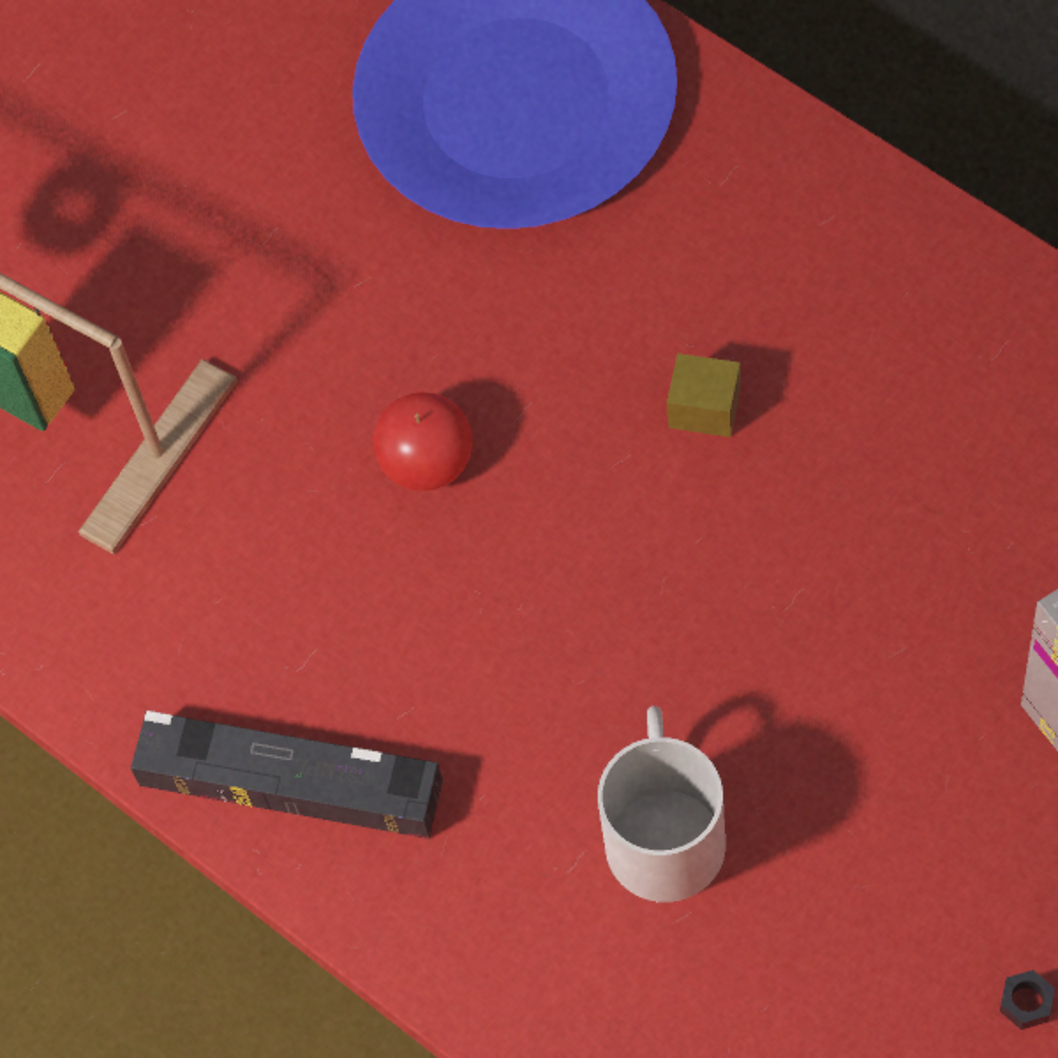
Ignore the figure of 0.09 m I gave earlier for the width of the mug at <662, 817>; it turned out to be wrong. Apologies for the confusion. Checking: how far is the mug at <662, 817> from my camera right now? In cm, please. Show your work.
Actual size ≈ 8.3 cm
Edge pixels: (599, 812), (721, 795)
Apparent size = √((721 − 599)² + (812 − 795)²) = 123 px
Focal length ≈ 3490 px
Distance from the camera = focal length × actual size / apparent size = 3490 × 8.3 / 123 = 235.5 cm
